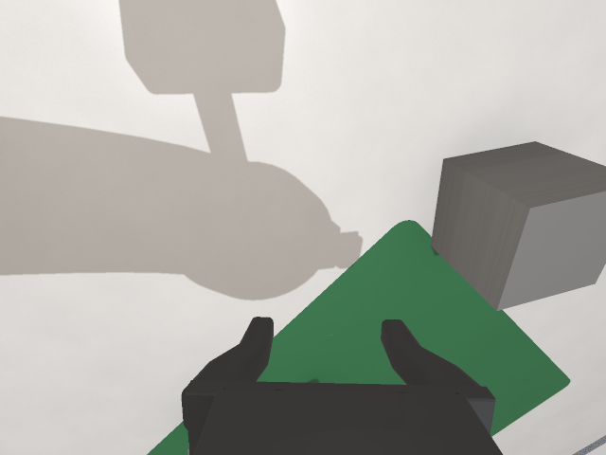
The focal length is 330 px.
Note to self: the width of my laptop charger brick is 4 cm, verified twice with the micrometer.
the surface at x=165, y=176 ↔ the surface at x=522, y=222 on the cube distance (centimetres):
16
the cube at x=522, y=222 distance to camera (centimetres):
14
